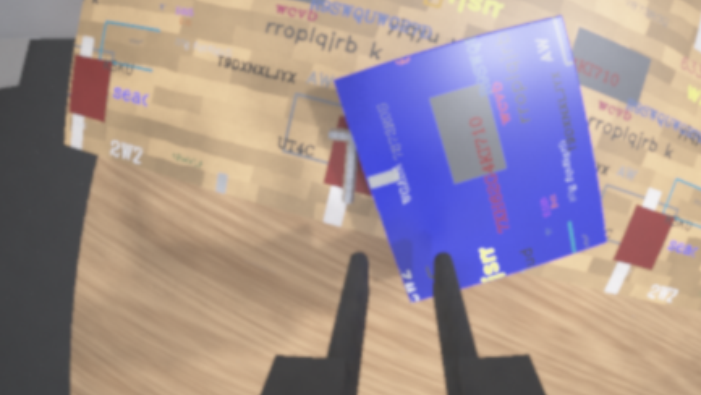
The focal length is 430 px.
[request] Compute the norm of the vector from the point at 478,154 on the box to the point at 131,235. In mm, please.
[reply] 216mm or so.
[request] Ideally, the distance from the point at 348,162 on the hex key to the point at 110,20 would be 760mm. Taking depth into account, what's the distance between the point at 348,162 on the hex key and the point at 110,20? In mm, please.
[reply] That's roughly 168mm.
